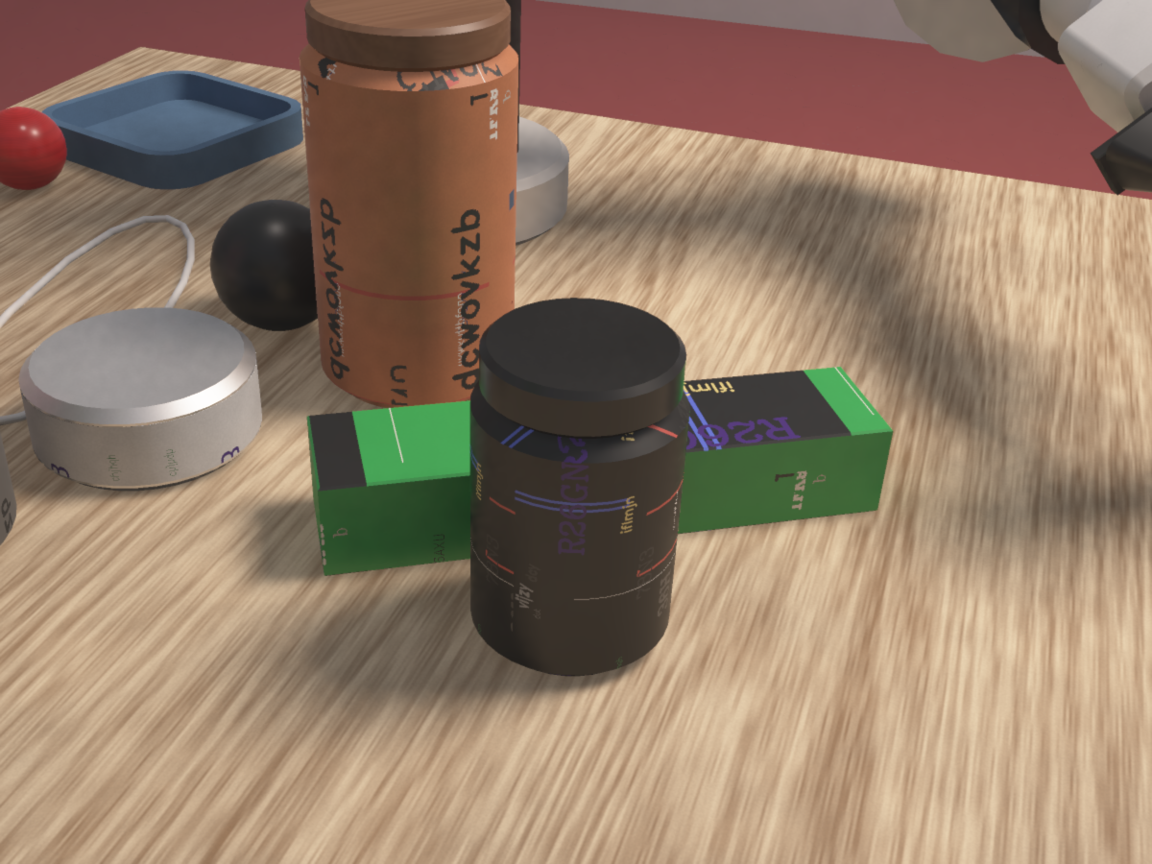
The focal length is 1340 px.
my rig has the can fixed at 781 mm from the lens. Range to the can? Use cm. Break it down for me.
Depth = 78.1 cm (as stated)
So the depth is 78.1 cm.
